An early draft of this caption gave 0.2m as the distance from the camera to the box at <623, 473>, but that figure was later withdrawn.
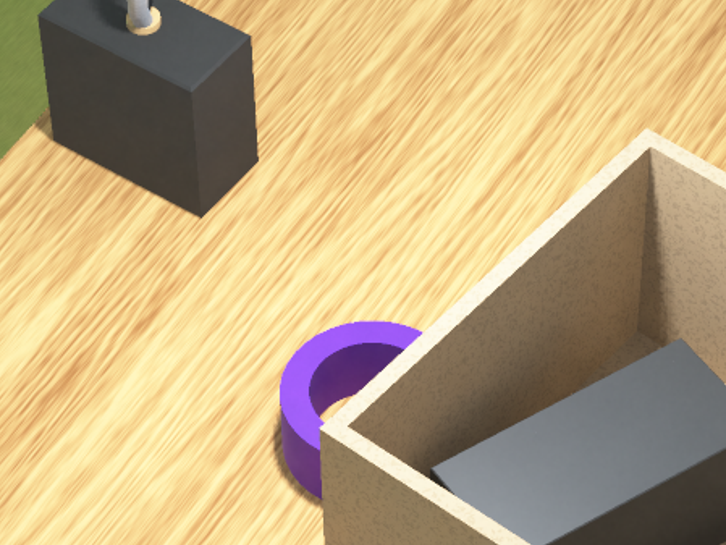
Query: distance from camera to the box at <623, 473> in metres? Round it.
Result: Approximately 1.8m
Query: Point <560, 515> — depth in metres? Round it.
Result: Approximately 1.8m
